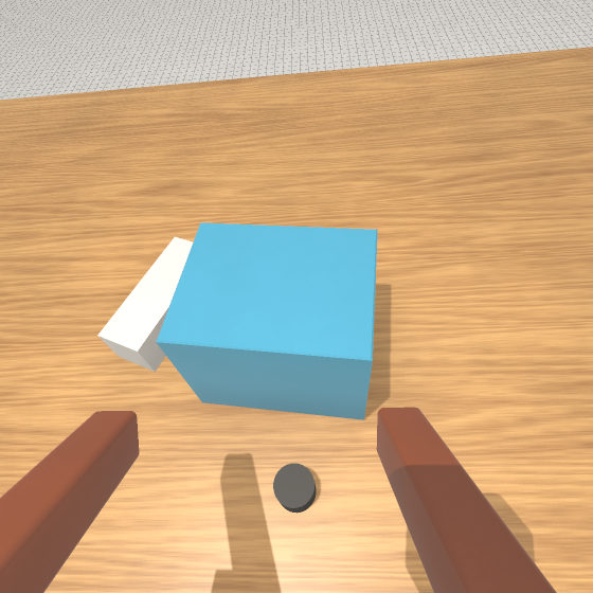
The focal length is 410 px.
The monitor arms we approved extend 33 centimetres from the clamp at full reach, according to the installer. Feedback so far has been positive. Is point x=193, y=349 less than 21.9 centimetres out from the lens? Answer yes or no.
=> yes
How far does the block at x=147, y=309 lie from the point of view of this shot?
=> approximately 24.6 centimetres
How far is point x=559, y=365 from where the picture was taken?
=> approximately 23.2 centimetres
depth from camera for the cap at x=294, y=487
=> approximately 19.4 centimetres
